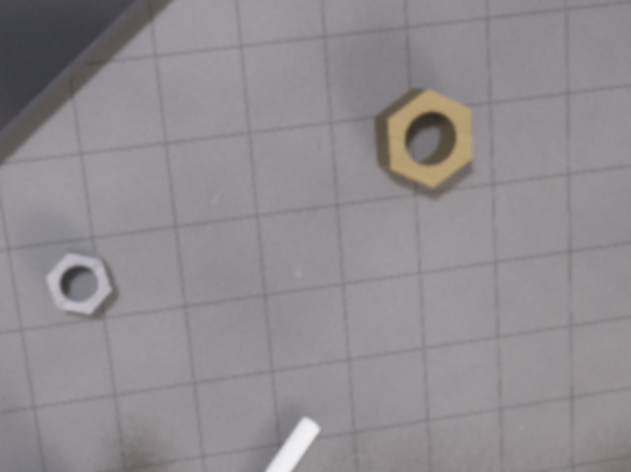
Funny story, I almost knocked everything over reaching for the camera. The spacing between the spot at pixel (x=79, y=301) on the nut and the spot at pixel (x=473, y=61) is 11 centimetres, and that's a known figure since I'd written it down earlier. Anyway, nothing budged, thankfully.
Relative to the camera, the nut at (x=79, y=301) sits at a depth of 22.5 centimetres.
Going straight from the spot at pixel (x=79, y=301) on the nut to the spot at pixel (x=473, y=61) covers 11 centimetres.
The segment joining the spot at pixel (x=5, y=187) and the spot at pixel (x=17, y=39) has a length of 3.4 centimetres.
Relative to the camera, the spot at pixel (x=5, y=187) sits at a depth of 22.1 centimetres.
